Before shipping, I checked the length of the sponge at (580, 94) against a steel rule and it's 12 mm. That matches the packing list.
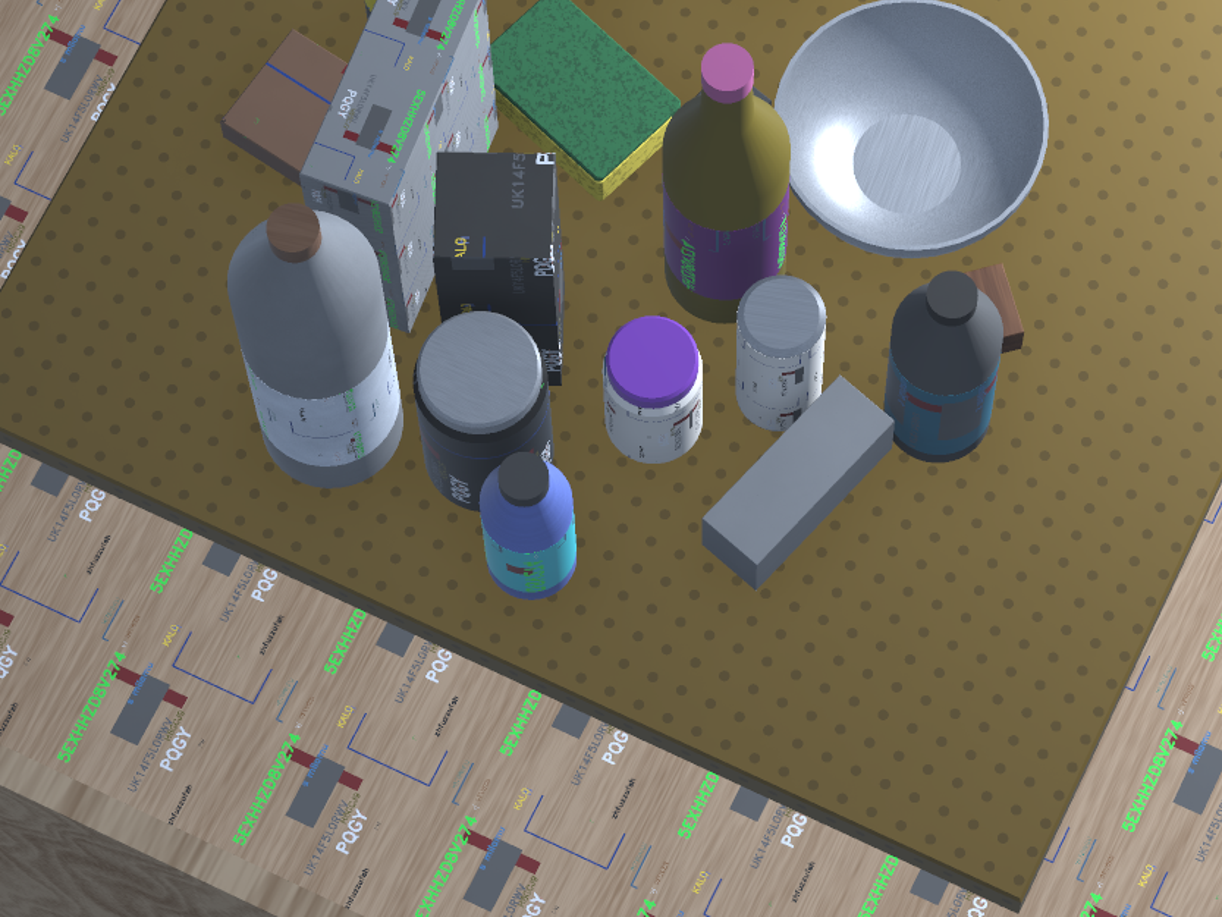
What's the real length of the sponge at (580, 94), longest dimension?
I think there's been a mix-up: it looks like 12cm, not 12 mm.
